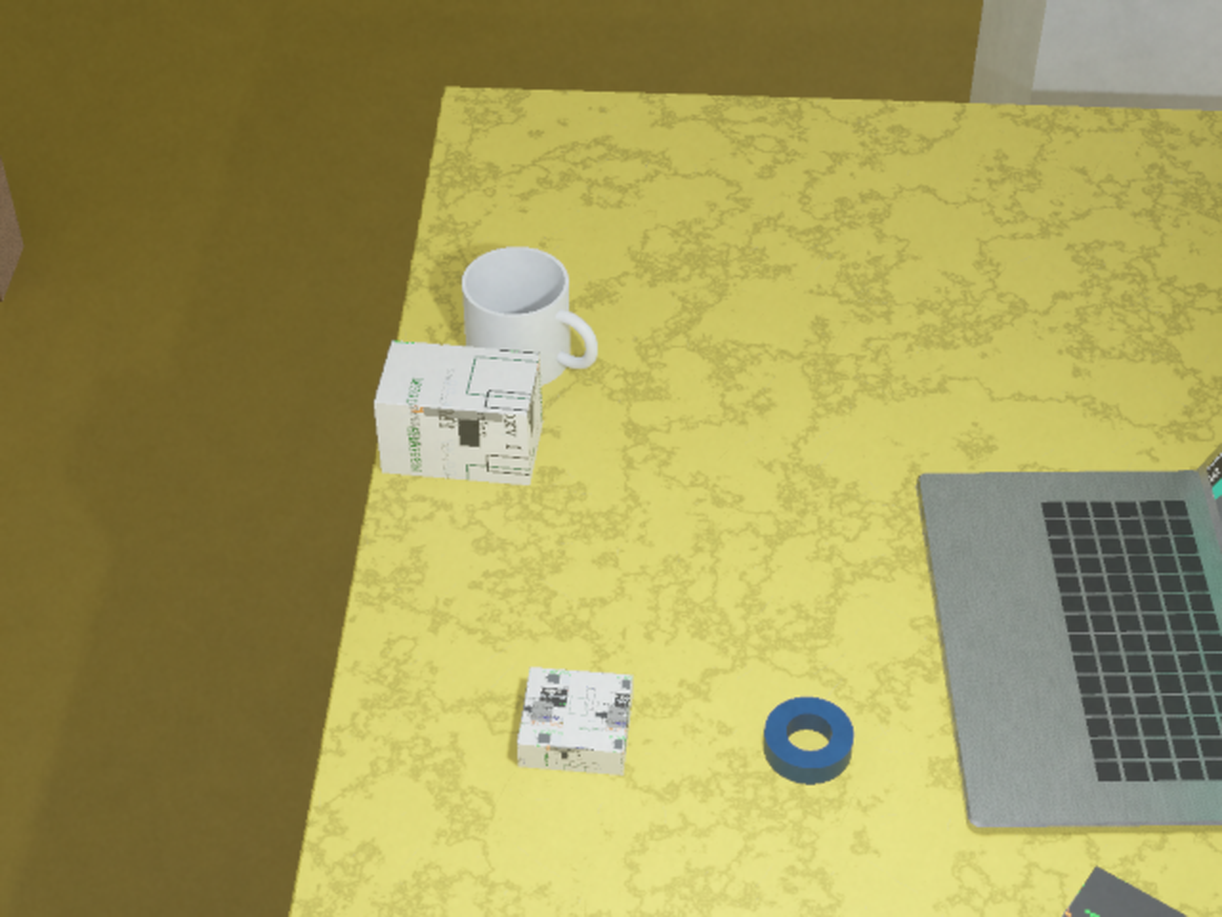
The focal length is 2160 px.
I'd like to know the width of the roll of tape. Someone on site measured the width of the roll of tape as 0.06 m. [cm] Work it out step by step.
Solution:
Physical size = 6.0 cm (given)
So the width is 6.0 cm.
